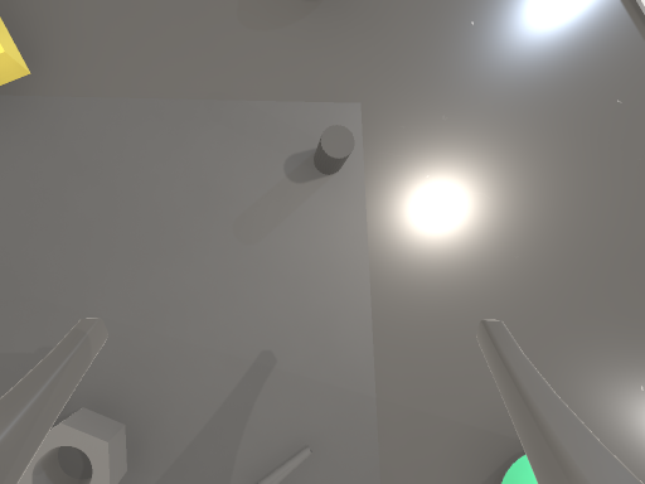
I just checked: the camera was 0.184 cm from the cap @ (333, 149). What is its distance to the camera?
That 0.184 cm doesn't fit this picture. I'd estimate 0.184 m.
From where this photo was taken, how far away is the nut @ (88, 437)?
about 0.168 m
